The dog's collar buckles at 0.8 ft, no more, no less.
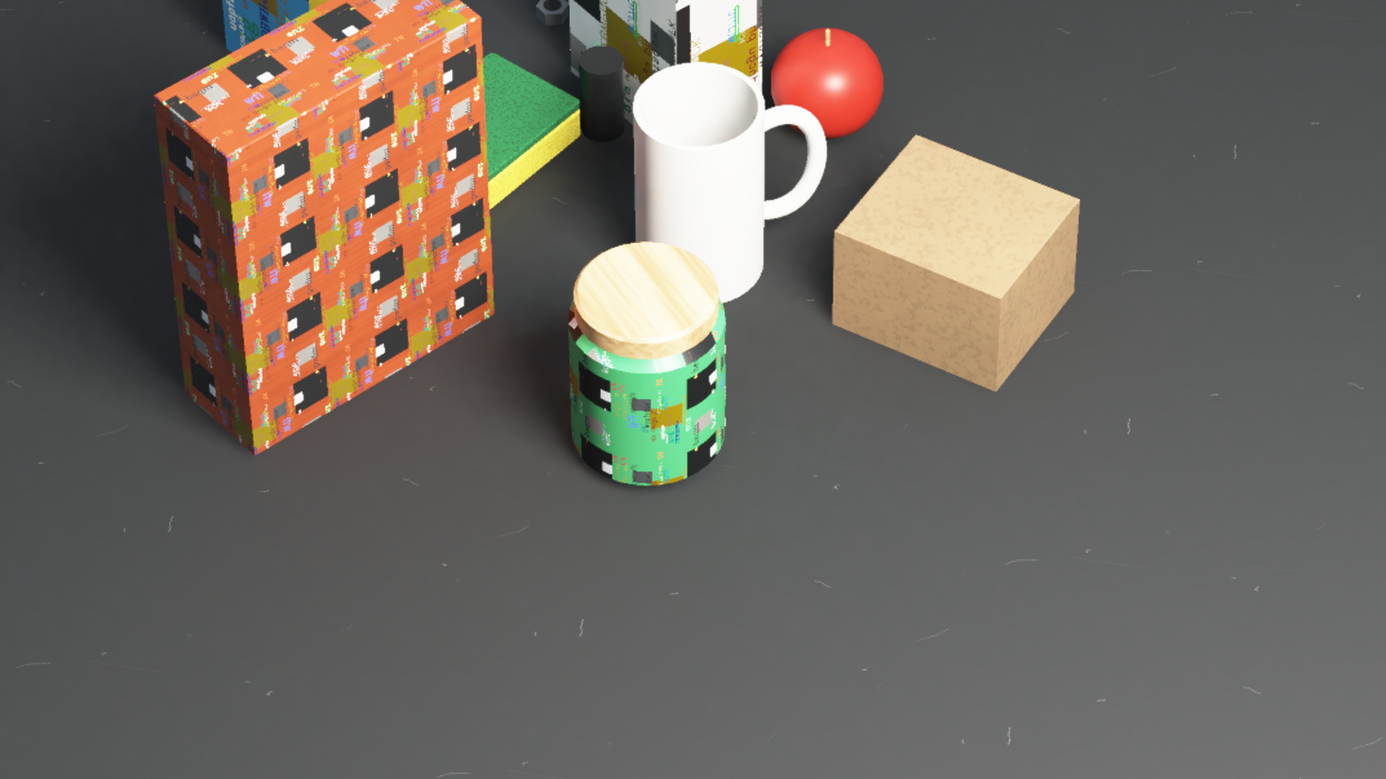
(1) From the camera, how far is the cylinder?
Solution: 8.9 ft
